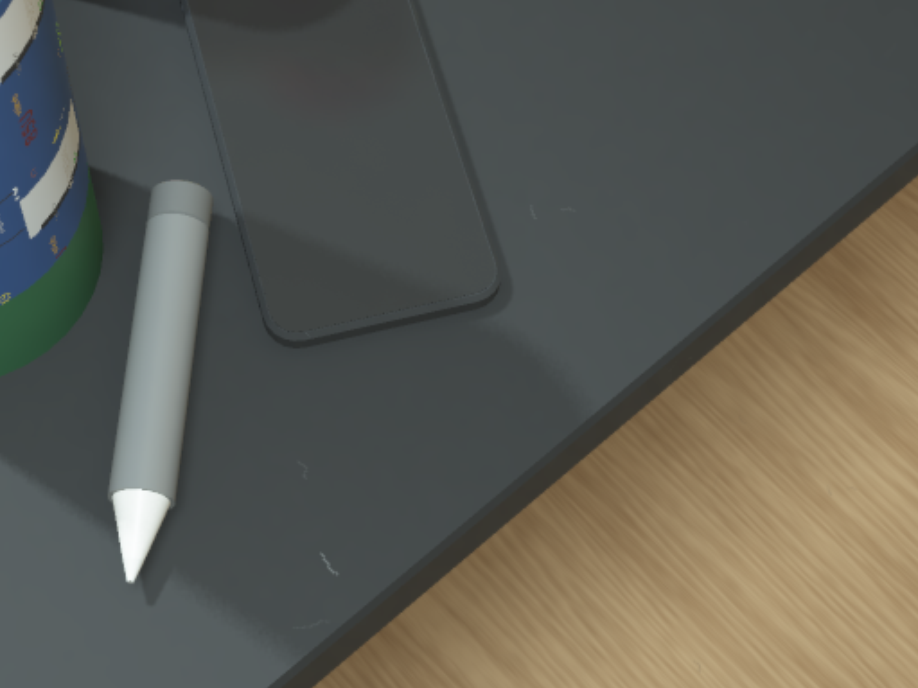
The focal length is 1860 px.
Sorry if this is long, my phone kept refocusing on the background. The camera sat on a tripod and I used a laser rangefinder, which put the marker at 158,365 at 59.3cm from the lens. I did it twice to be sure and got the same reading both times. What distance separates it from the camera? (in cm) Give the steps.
Distance from the camera = 59.3 cm (from the question)
No estimate is needed, so the answer is 59.3 cm.
